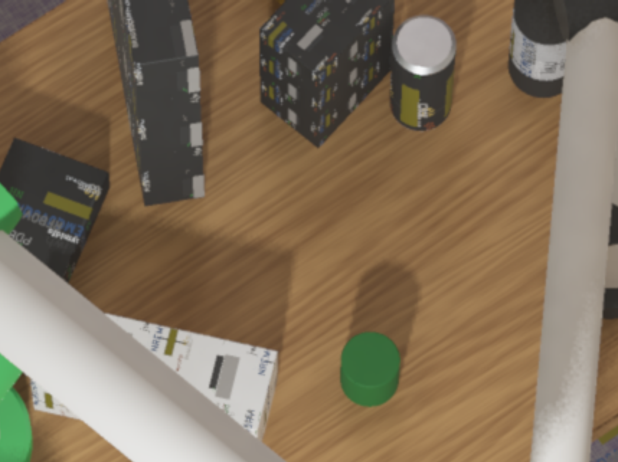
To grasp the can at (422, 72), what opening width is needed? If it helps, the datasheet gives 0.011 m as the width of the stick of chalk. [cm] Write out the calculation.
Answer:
Distance ~ 443.0 cm
Endpoints: (390, 71), (452, 75)
Apparent span = sqrt((452 - 390)**2 + (75 - 71)**2) = 62 px
Focal length ~ 5340 px
Physical span = distance * apparent span / focal length = 443.0 * 62 / 5340 = 5.1 cm
